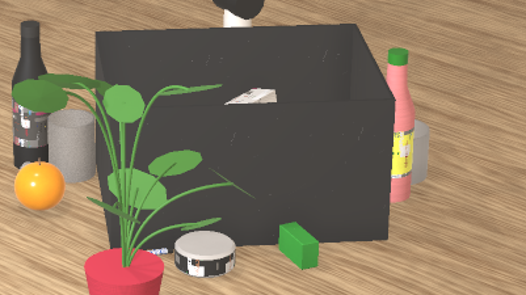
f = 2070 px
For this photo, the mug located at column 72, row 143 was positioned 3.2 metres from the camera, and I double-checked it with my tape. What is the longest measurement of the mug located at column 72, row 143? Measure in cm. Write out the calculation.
Depth ≈ 320.0 cm (as stated)
Opposite edges: (71, 109), (71, 181)
Span in the image = 181 - 109 = 72 px
Actual span = depth * span in the image / focal length = 320.0 * 72 / 2070 = 11.1 cm
